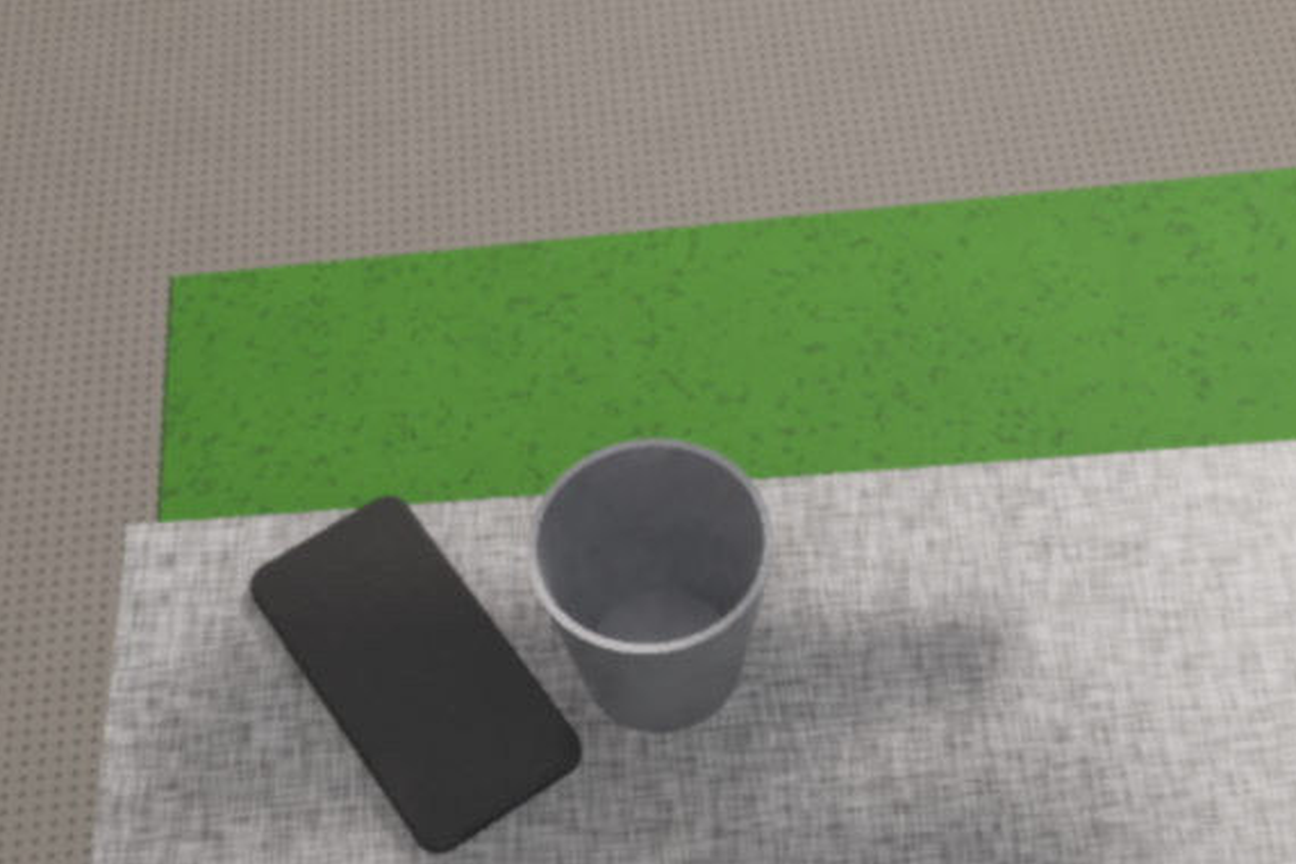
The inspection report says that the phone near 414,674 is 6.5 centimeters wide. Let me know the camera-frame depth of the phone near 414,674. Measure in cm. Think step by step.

Actual span = 6.5 cm (as stated)
Edges: (337, 721), (490, 618)
Span in the image = sqrt((490 - 337)^2 + (721 - 618)^2) = 184 px
Focal length: about 2530 px
Distance from the camera = focal length * actual span / span in the image = 2530 * 6.5 / 184 = 89.4 cm
